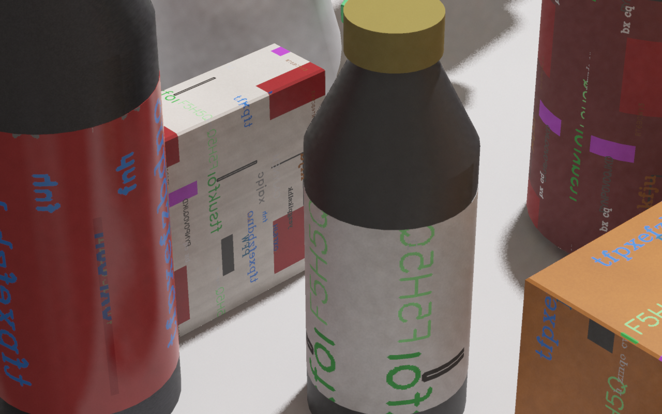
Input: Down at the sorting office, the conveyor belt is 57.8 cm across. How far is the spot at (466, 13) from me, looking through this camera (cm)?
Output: around 79.6 cm
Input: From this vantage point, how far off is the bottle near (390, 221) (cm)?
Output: around 48 cm
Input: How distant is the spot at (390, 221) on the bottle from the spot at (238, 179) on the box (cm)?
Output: around 10.1 cm
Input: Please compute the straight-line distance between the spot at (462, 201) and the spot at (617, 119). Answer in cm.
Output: around 10.8 cm
